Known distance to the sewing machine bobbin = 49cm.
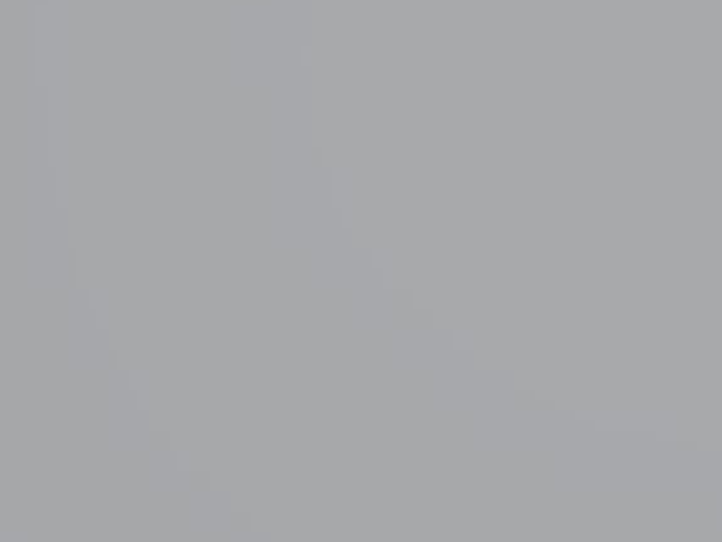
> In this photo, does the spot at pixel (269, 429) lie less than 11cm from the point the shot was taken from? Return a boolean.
false
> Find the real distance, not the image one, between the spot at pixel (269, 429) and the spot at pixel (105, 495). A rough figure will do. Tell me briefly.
The straight-line distance between the spot at pixel (269, 429) and the spot at pixel (105, 495) is 2cm.
